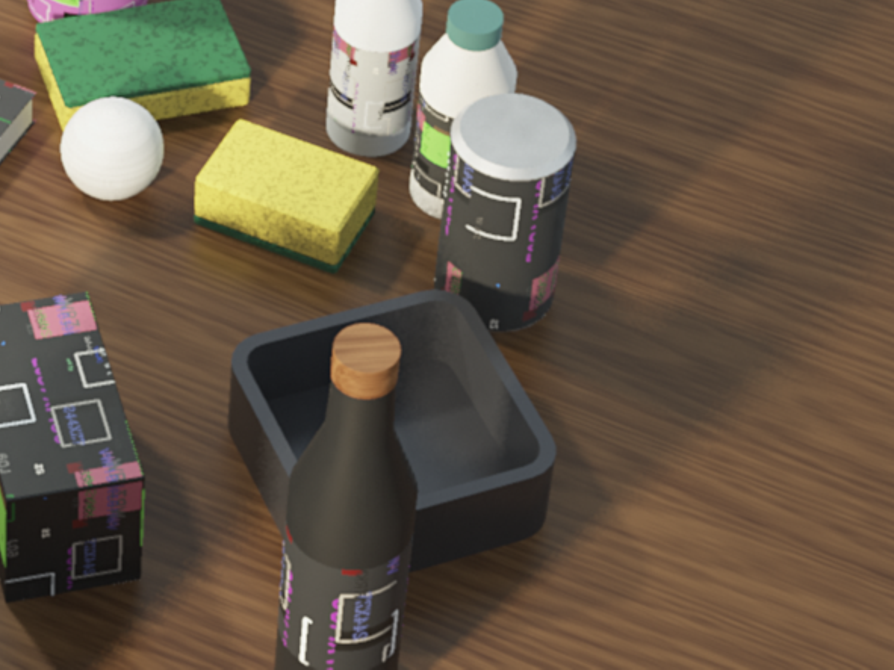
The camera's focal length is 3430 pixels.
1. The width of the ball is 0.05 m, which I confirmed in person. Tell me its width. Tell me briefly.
For the ball, the width is 0.05 m.
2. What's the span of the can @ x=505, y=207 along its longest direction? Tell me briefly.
The longest visible dimension of the can @ x=505, y=207 is 0.12 m.
